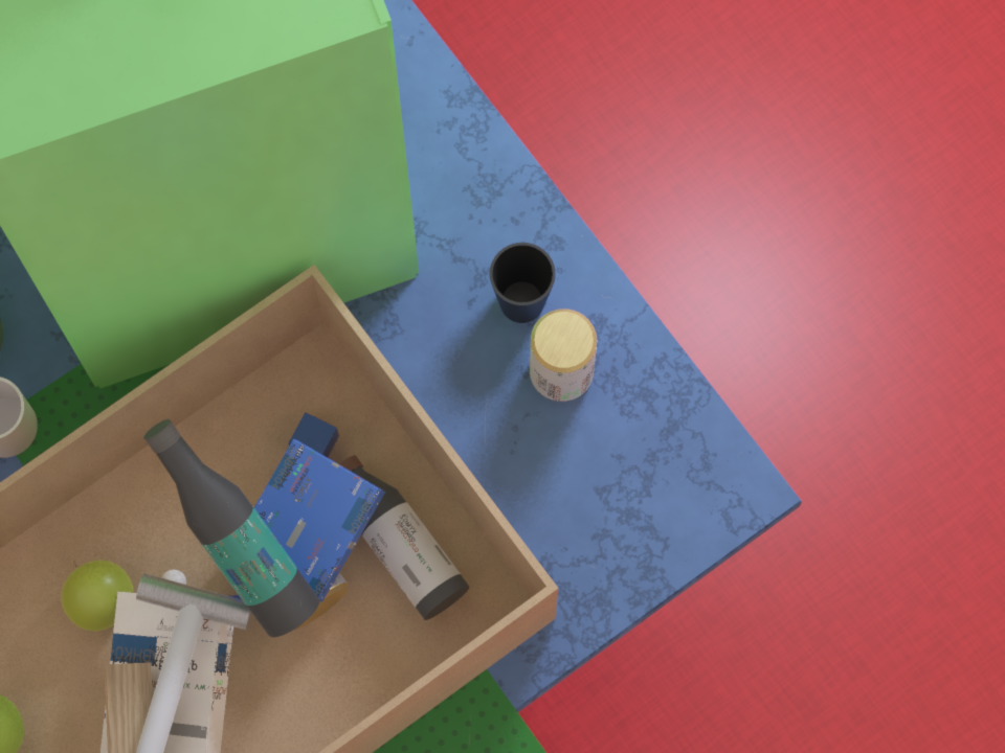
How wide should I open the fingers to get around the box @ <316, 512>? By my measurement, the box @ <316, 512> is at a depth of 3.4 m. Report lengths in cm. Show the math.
Depth ~ 340.0 cm (given)
Opposite edges: (261, 493), (353, 546)
Span in the image = sqrt((353 - 261)**2 + (546 - 493)**2) = 106 px
Focal length ~ 2680 px
Real span = depth * span in the image / focal length = 340.0 * 106 / 2680 = 13.4 cm
